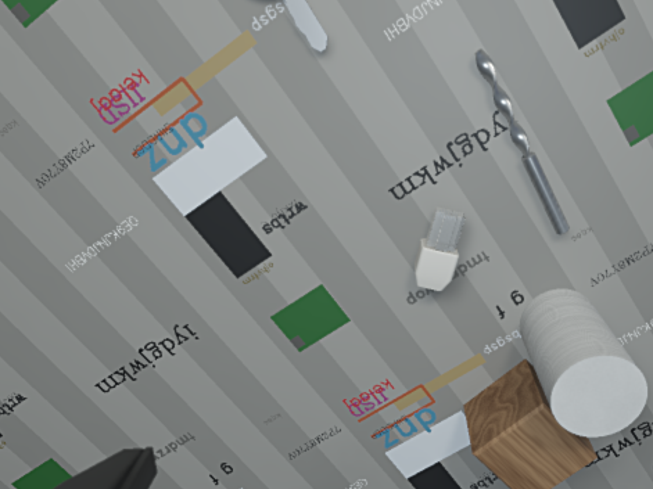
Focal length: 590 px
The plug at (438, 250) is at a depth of 23.2 cm.
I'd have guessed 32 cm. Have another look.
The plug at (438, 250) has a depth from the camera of 23.2 cm.
